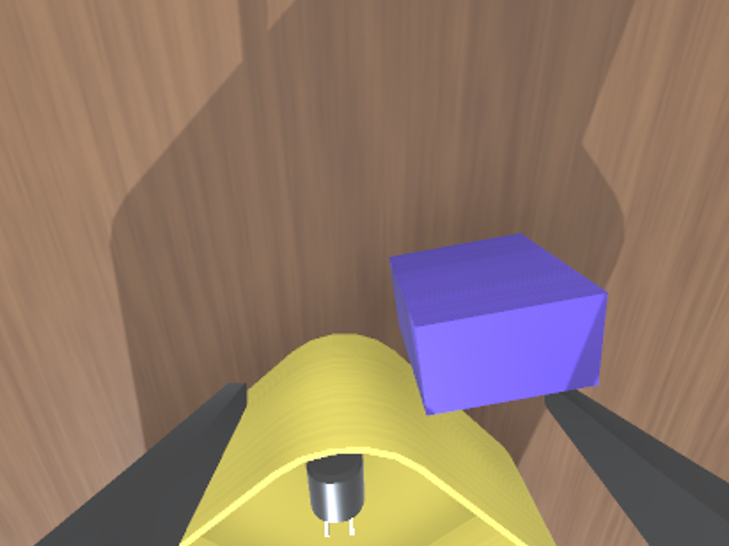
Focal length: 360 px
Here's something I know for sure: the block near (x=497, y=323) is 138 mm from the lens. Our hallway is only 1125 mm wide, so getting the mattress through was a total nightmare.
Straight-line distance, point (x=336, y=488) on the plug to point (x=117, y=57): 239 mm.
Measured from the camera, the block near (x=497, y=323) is 138 mm away.
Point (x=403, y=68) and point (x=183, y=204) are 122 mm apart.
